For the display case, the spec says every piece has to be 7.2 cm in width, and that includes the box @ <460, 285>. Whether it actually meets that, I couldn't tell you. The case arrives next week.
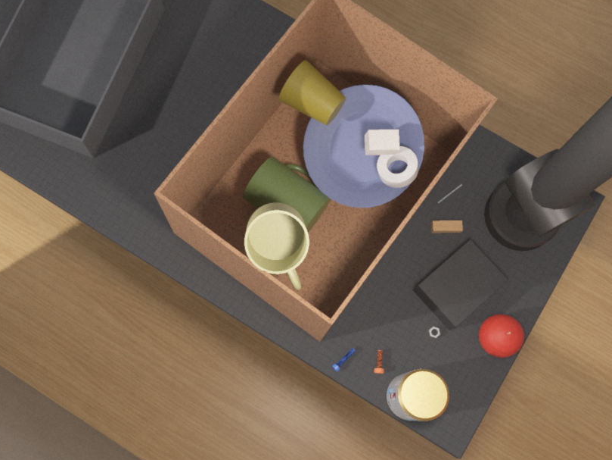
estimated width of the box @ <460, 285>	8.7 cm.
